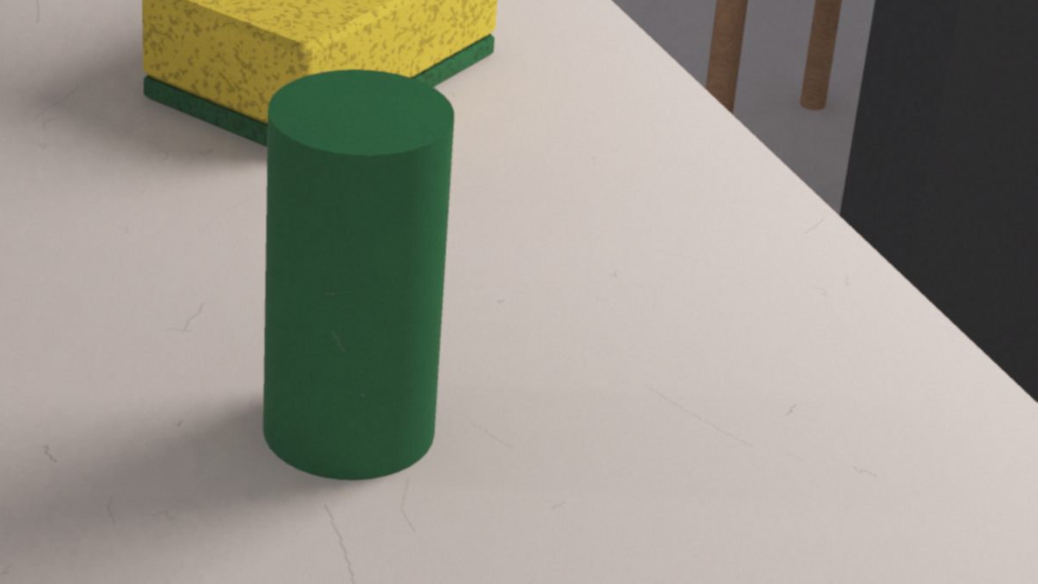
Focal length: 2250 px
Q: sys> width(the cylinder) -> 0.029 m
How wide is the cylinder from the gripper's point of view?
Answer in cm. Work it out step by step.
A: Actual size ≈ 2.9 cm (given)
So the width is 2.9 cm.
